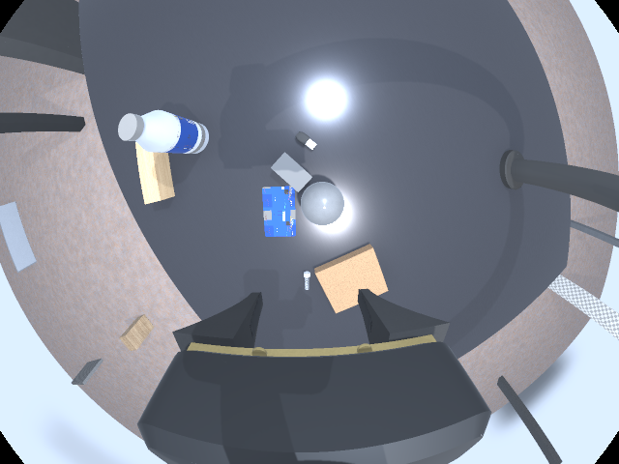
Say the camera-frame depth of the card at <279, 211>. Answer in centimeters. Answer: 38 centimeters
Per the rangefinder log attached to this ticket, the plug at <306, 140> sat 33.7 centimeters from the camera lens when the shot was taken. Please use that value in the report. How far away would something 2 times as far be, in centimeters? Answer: 67.4 centimeters
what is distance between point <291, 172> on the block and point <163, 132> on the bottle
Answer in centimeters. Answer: 18.8 centimeters
